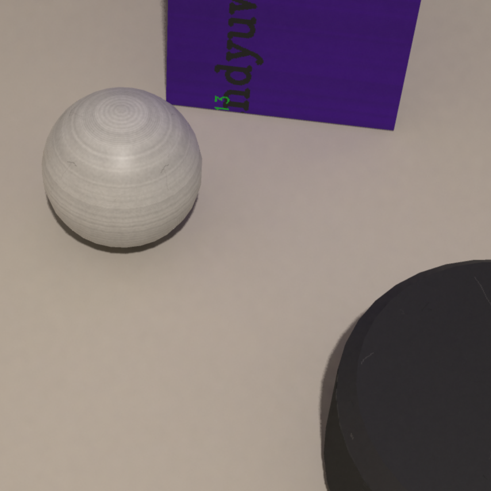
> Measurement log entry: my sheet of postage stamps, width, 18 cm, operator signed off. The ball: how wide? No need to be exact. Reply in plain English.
I'd put it at 4 cm.
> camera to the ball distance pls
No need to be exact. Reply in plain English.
Depth: 33 cm.
